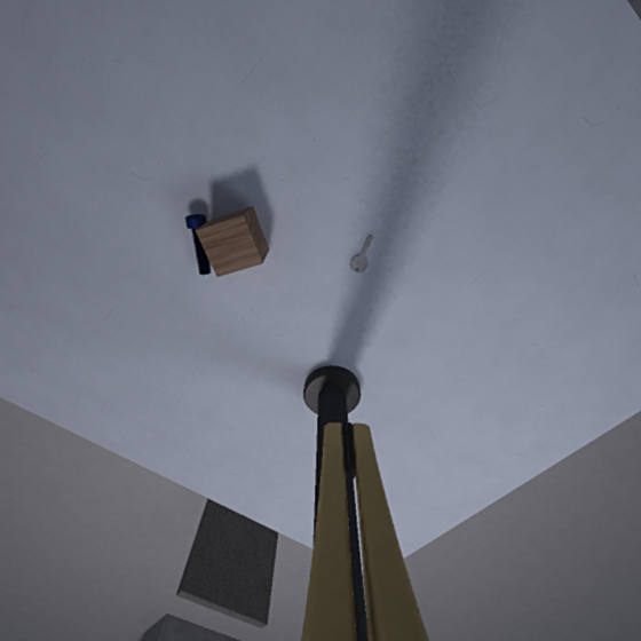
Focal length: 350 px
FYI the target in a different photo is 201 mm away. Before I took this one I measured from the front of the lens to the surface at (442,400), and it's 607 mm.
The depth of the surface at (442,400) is 607 mm.
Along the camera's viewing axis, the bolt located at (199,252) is 474 mm out.
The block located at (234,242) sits 424 mm from the camera.
